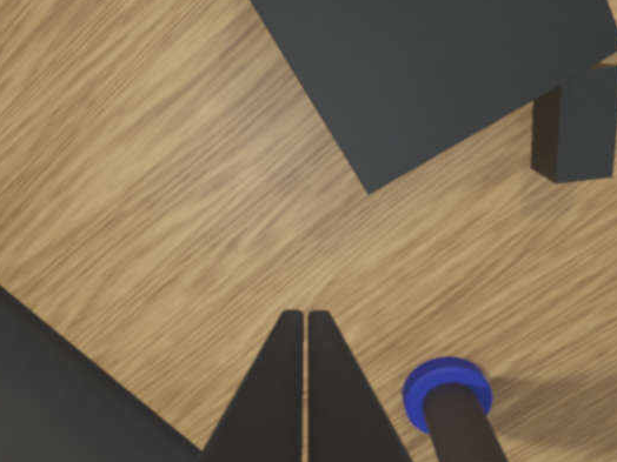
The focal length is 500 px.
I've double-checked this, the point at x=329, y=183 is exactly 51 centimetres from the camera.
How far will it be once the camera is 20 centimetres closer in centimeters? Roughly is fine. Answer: 31 centimetres
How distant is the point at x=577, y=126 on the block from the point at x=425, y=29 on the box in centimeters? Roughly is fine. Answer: ~18 centimetres
